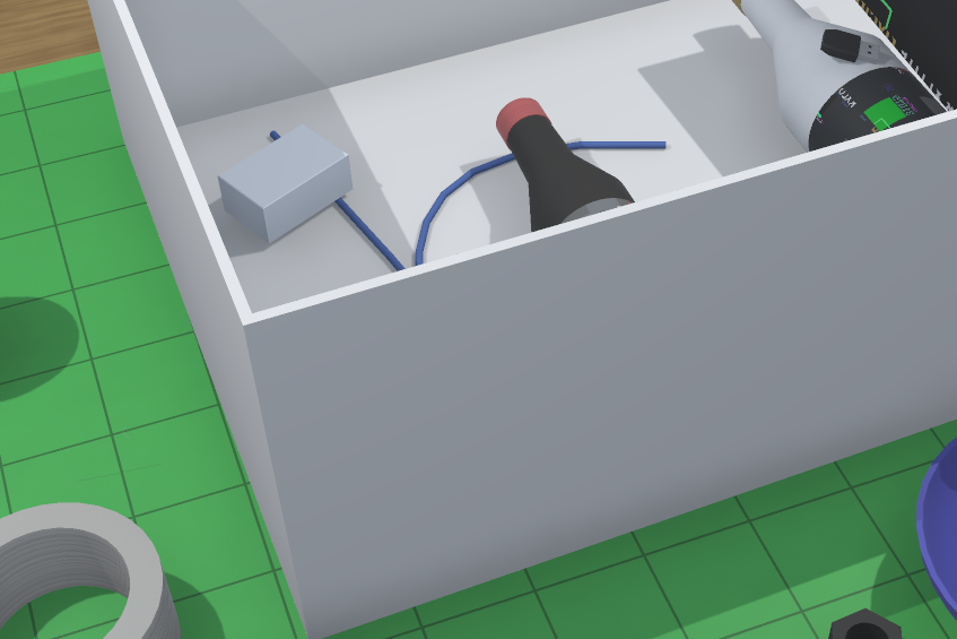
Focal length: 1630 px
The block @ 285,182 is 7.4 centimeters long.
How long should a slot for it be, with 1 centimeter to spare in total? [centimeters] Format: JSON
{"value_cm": 8.4}
